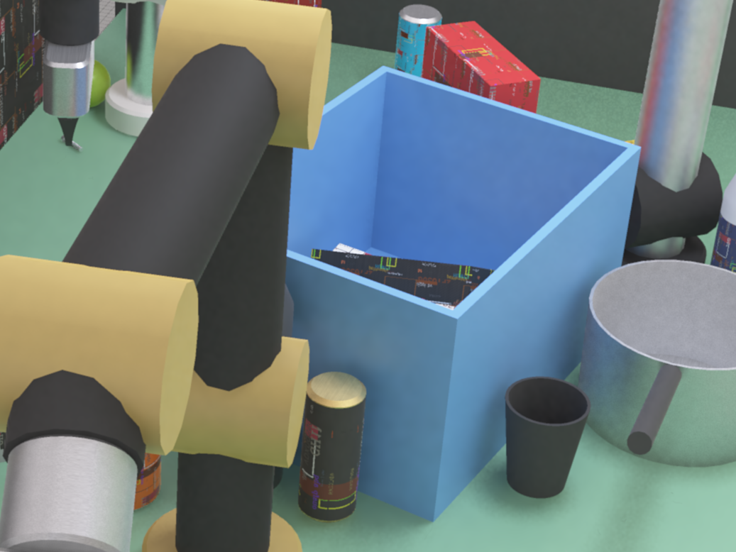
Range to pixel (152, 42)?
Approximately 2.31 metres.

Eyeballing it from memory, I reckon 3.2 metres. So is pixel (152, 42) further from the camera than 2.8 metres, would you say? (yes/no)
no

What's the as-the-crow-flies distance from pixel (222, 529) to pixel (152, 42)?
Close to 0.88 metres.

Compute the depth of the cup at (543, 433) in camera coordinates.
The depth is 1.75 metres.

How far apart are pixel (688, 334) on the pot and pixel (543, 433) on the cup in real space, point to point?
Around 0.32 metres, point to point.

